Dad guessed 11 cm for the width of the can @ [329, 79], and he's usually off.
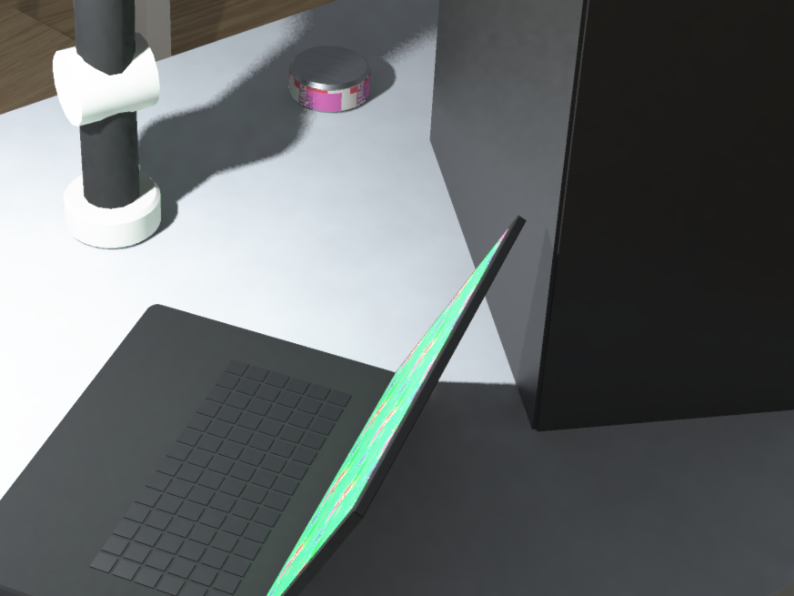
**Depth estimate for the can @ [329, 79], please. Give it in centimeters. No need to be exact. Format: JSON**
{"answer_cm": 198}

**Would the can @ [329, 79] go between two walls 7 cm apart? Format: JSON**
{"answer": false}

